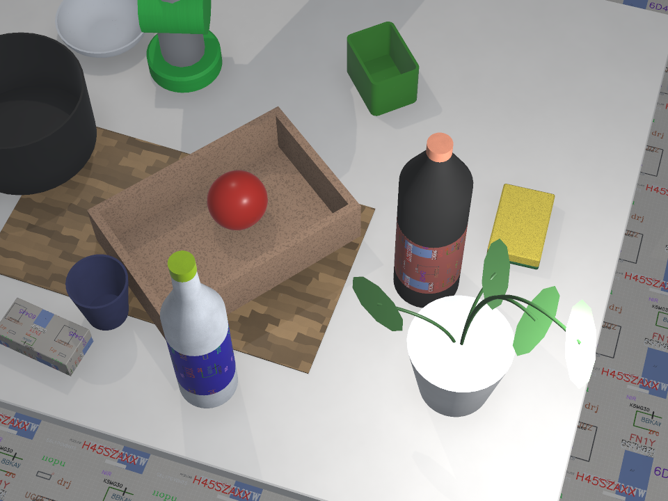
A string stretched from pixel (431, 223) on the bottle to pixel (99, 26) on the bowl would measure 71 cm.
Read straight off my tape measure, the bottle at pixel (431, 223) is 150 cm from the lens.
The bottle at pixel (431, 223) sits 150 cm from the camera.
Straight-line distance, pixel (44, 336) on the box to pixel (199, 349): 27 cm.
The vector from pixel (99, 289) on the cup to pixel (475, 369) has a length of 52 cm.
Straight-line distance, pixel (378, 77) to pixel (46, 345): 63 cm.
